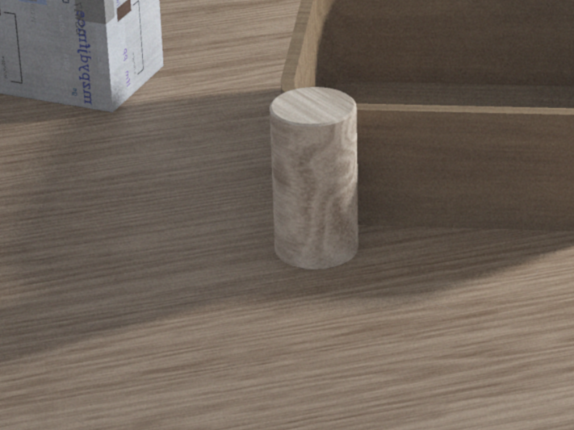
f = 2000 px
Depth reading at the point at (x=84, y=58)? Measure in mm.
1080 mm
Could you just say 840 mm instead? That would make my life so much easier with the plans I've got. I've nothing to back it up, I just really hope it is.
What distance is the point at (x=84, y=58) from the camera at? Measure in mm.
1080 mm
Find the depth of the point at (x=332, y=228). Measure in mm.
929 mm
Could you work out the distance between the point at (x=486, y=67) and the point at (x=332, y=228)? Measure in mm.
208 mm
